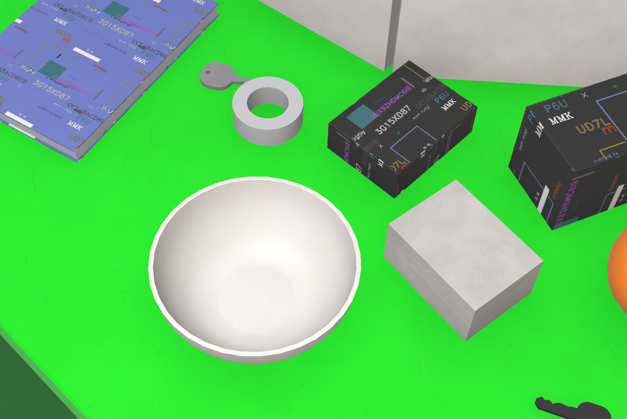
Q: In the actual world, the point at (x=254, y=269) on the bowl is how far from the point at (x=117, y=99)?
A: about 18.4 cm
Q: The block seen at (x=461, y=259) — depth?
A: about 64.6 cm
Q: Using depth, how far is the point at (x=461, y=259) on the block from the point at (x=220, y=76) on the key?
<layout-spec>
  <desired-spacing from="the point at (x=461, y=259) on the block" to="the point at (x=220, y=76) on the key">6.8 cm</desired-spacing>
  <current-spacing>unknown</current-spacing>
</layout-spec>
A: about 26.2 cm
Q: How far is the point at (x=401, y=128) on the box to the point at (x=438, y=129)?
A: about 2.8 cm
